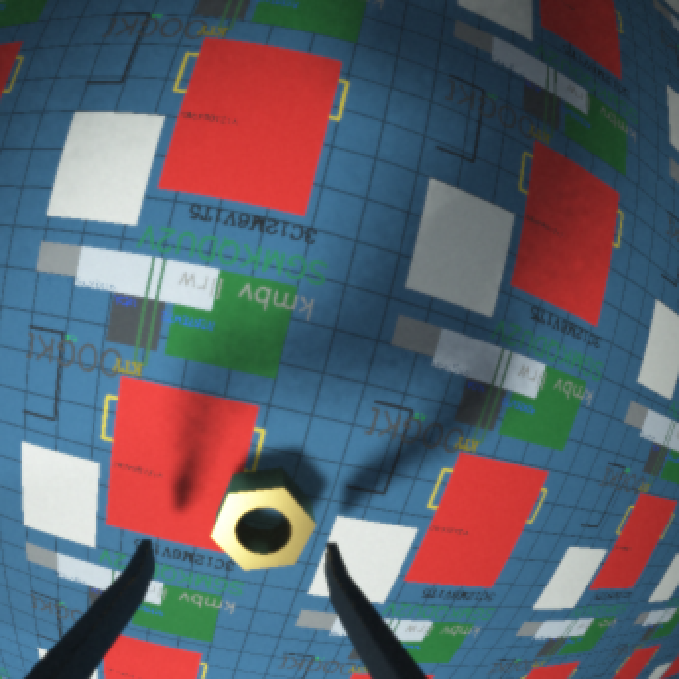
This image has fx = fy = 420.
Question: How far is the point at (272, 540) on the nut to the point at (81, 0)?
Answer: It comes to 28.2 centimeters.

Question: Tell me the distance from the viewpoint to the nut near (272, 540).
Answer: That's 16.7 centimeters.

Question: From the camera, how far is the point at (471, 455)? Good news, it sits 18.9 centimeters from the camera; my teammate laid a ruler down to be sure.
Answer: Using the given value, 18.9 centimeters.

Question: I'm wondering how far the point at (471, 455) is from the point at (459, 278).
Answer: Straight line: 8.2 centimeters.

